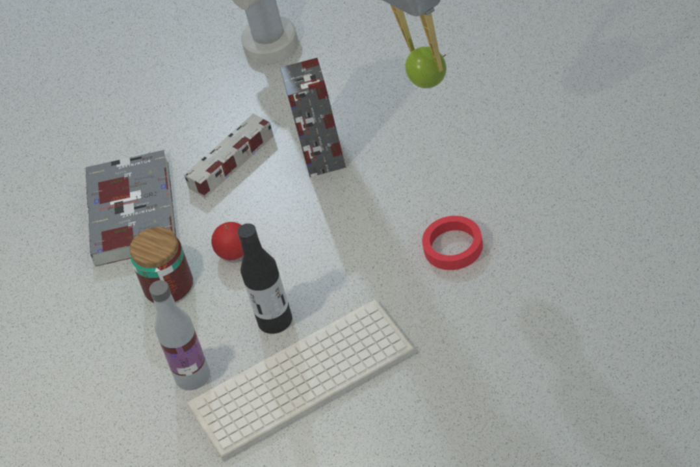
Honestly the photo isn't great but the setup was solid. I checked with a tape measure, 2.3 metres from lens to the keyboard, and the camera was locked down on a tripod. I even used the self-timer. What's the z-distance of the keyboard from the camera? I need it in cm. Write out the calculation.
Distance ≈ 230.0 cm (your figure)
No estimate is needed, so the answer is 230.0 cm.
